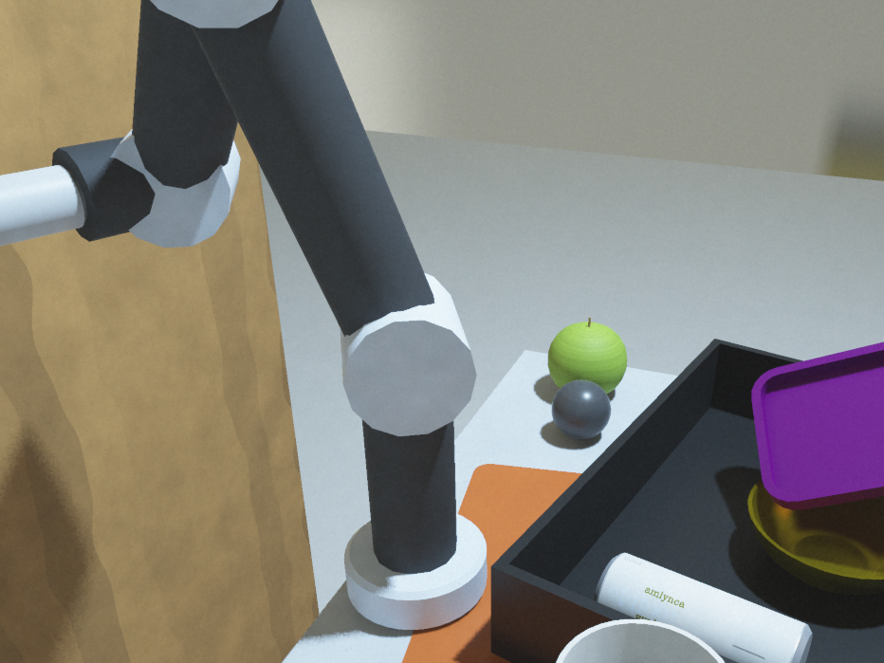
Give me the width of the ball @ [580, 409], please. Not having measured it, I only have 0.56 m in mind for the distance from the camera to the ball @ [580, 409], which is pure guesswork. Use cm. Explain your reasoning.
Distance from the camera: about 77.7 cm
Edges: (551, 409), (610, 409)
Apparent size = 610 - 551 = 59 px
Focal length: about 840 px
Physical size = distance from the camera * apparent size / focal length = 77.7 * 59 / 840 = 5.5 cm
